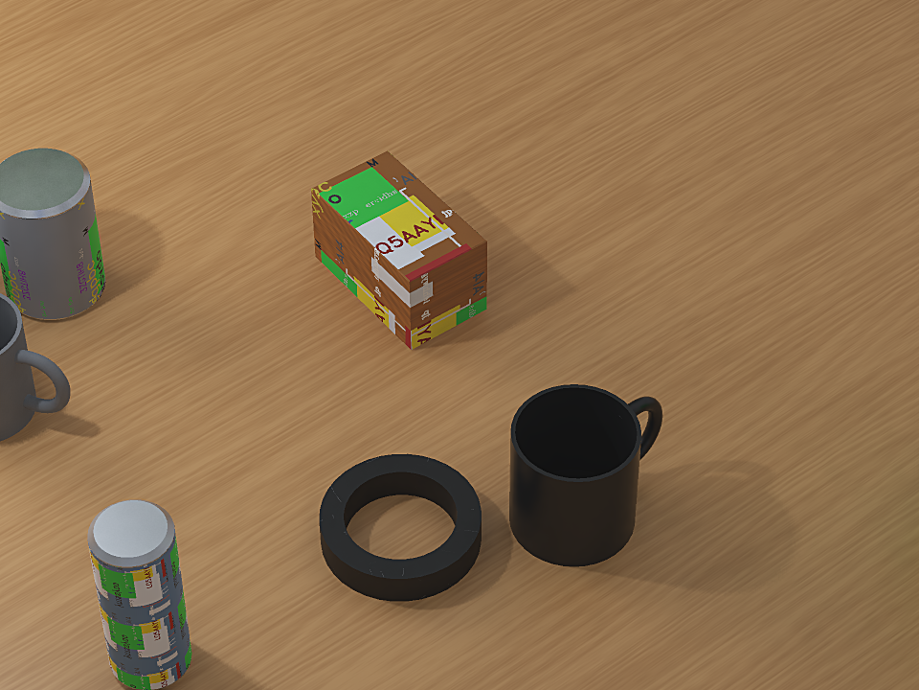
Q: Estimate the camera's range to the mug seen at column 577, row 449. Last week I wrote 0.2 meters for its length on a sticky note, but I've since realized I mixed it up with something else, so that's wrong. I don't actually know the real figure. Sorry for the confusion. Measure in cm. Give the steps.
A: Actual size ≈ 12.1 cm
Edges: (561, 564), (593, 386)
Size in pixels = √((593 - 561)² + (564 - 386)²) = 181 px
Focal length ≈ 2430 px
Depth = focal length · actual size / size in pixels = 2430 · 12.1 / 181 = 162.4 cm
